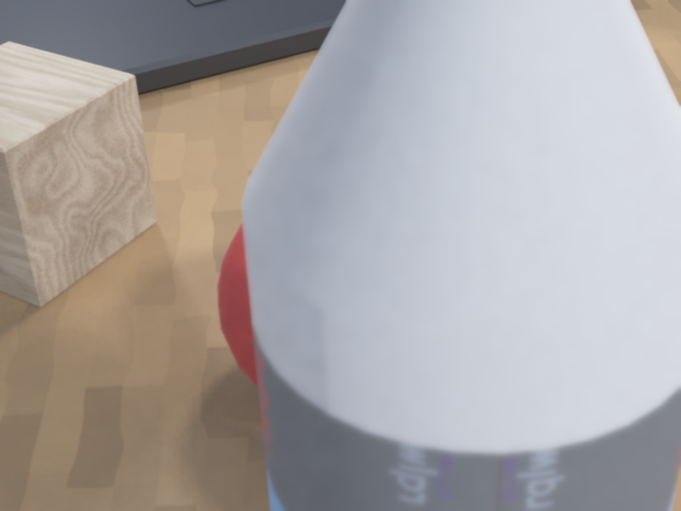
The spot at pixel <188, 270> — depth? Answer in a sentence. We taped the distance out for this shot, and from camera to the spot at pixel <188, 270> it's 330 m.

330 m can't be right. It looks like about 332 mm.

